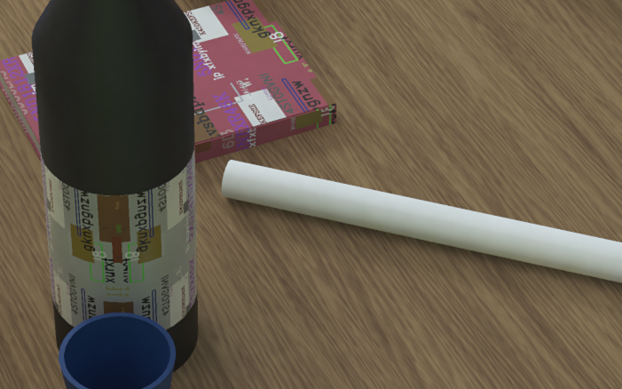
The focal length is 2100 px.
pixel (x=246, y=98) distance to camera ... 1440 millimeters
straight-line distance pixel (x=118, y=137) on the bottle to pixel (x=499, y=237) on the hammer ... 309 millimeters
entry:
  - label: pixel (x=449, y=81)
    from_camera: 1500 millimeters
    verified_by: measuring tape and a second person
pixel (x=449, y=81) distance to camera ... 1500 millimeters
